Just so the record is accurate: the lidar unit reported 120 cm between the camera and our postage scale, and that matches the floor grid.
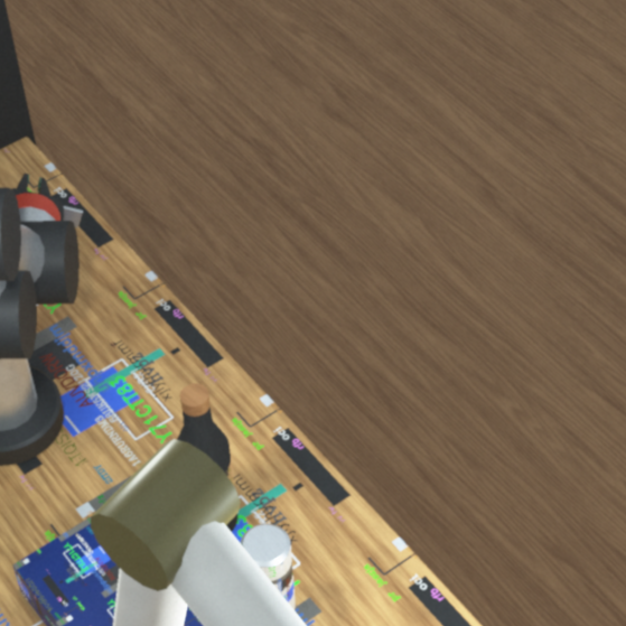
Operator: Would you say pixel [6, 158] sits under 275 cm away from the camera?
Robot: Yes.
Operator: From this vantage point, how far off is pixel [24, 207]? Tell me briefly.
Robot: Estimated at 196 cm.
